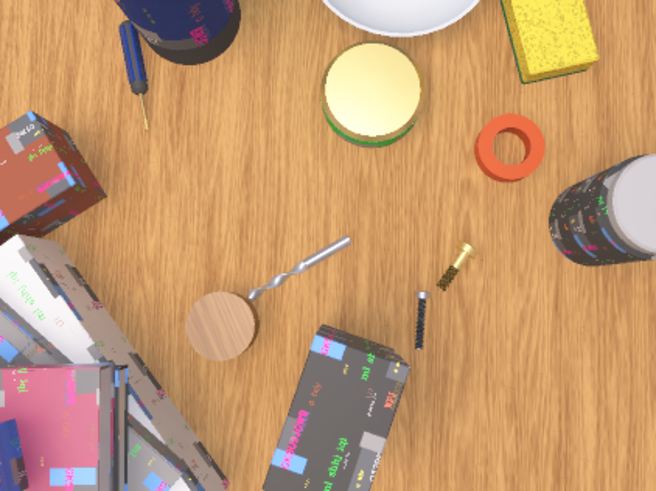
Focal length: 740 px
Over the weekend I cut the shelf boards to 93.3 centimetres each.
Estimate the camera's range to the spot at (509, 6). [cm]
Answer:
Roughly 61.1 centimetres.
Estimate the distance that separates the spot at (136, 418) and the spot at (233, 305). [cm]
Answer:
roughly 11.1 centimetres
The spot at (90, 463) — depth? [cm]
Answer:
About 46 centimetres from the camera.
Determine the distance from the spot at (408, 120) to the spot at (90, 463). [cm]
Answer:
I get 34.1 centimetres.
